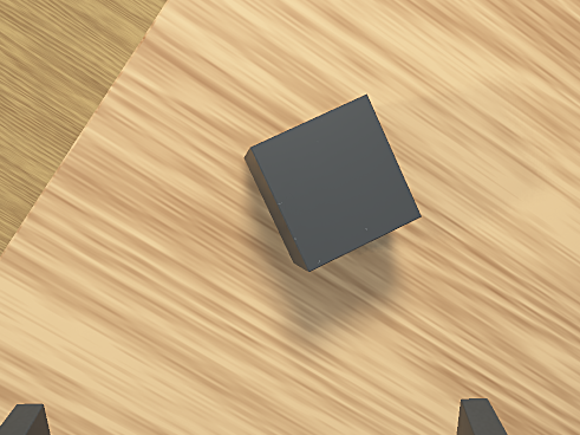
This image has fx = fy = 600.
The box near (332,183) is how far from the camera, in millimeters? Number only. 357
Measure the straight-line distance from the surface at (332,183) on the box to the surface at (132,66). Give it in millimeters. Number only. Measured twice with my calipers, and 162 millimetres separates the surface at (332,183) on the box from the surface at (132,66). 162
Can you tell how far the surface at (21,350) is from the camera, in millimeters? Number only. 401
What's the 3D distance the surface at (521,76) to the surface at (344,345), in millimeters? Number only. 237
